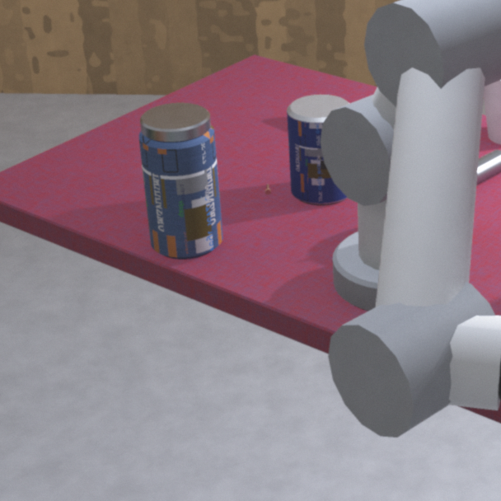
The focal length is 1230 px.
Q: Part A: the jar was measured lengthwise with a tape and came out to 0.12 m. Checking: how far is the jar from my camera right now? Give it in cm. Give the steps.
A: True size ~ 12.0 cm (as stated)
Edges: (173, 103), (190, 258)
Size in the image = sqrt((190 - 173)**2 + (258 - 103)**2) = 156 px
Depth = focal length * true size / size in the image = 1230 * 12.0 / 156 = 94.6 cm
